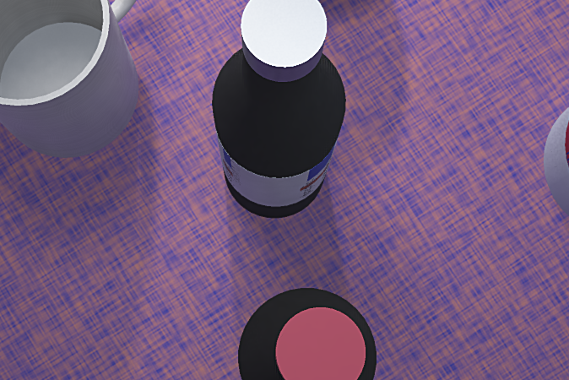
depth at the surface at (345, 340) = 31.3 centimeters
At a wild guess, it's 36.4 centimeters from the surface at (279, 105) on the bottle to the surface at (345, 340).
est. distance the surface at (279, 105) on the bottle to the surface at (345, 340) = 10.7 centimeters
